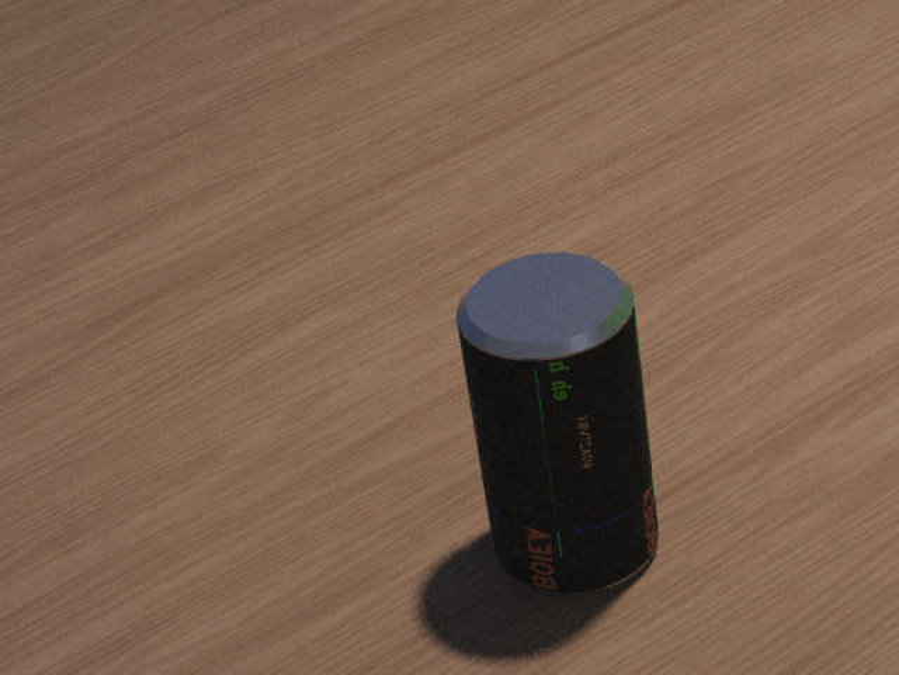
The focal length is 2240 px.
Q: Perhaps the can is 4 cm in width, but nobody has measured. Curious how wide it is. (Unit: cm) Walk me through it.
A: Depth ~ 84.2 cm
Edge pixels: (475, 432), (644, 415)
Size in the image = sqrt((644 - 475)**2 + (432 - 415)**2) = 170 px
Real size = depth * size in the image / focal length = 84.2 * 170 / 2240 = 6.4 cm
